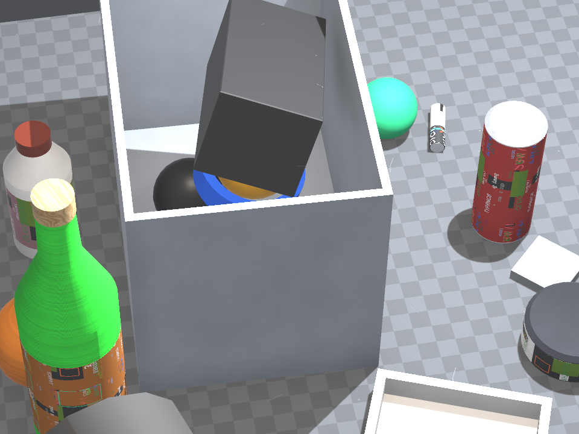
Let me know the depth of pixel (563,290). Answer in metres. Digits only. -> 1.54
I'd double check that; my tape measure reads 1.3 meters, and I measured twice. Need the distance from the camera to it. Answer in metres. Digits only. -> 1.3
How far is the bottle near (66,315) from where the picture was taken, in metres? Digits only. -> 1.1
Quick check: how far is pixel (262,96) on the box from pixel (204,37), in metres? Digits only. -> 0.19
